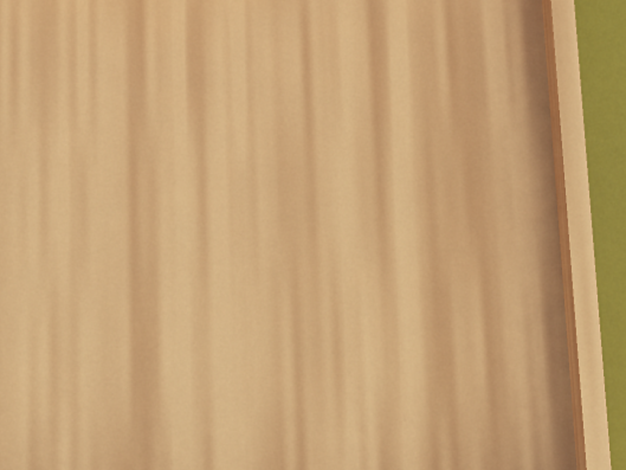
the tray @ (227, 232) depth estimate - 446 millimeters
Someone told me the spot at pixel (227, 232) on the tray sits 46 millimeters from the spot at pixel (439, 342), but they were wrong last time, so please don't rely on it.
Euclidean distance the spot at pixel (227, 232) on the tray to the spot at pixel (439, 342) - 31 millimeters
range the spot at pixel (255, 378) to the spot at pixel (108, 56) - 50 millimeters
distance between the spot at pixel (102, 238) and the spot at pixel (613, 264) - 67 millimeters
